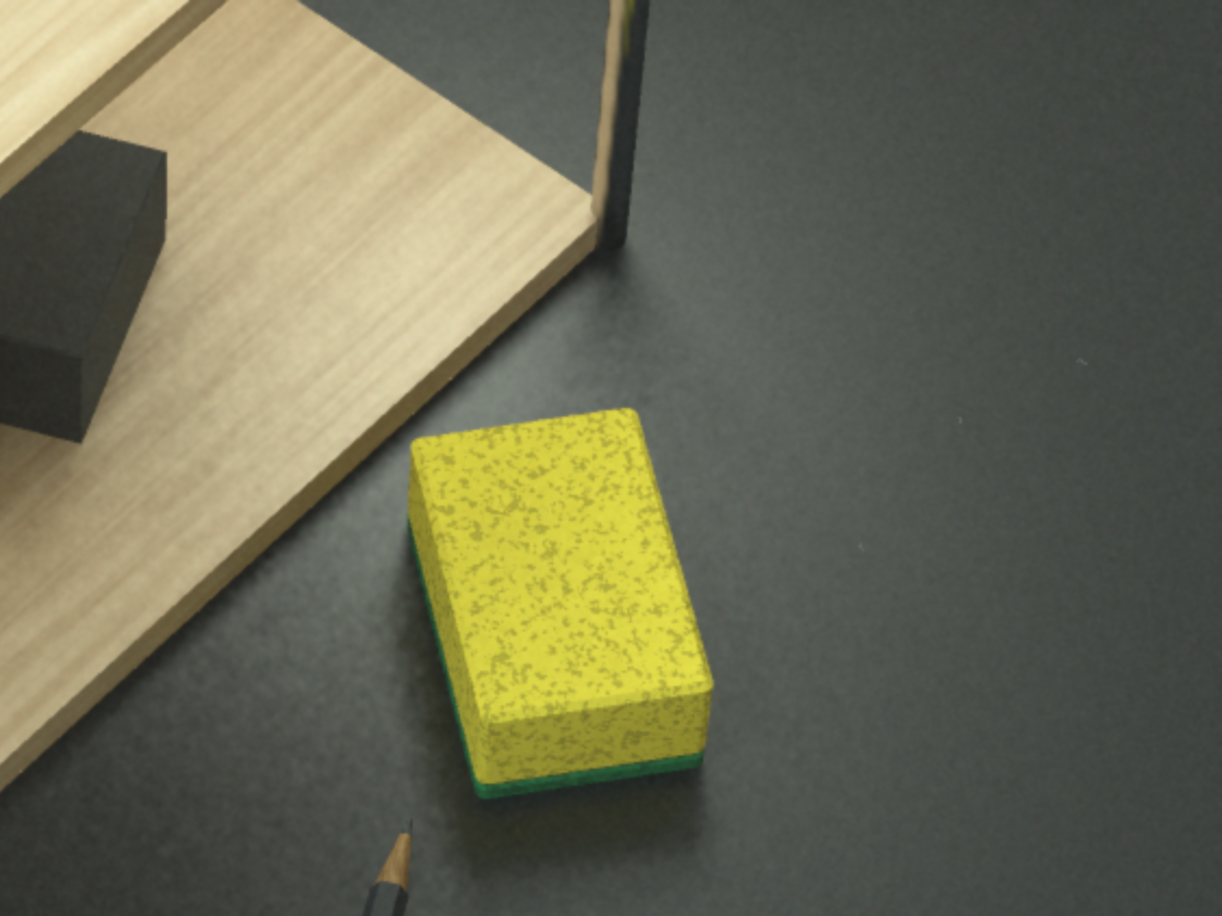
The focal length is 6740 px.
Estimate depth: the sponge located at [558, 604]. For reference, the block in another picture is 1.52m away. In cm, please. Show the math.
Actual size ≈ 6.9 cm
Edges: (434, 634), (680, 571)
Size in pixels = sqrt((680 - 434)^2 + (634 - 571)^2) = 254 px
Distance = focal length * actual size / size in pixels = 6740 * 6.9 / 254 = 183.1 cm
